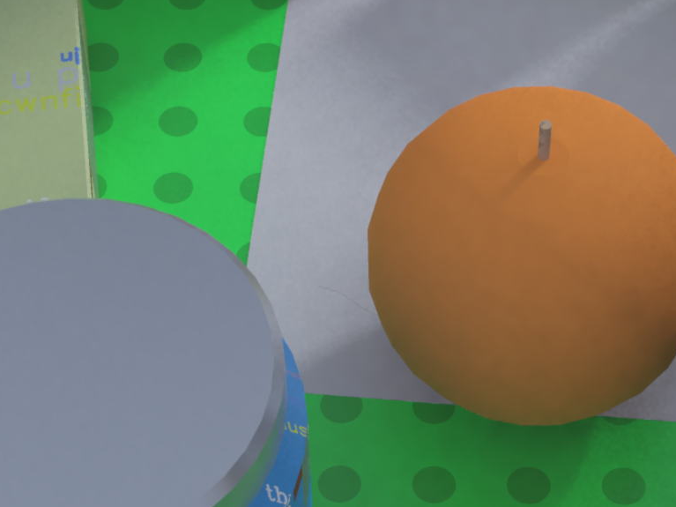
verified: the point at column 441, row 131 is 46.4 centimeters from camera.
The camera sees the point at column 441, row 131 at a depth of 46.4 centimeters.
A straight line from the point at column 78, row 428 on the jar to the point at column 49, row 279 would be 2.8 centimeters long.
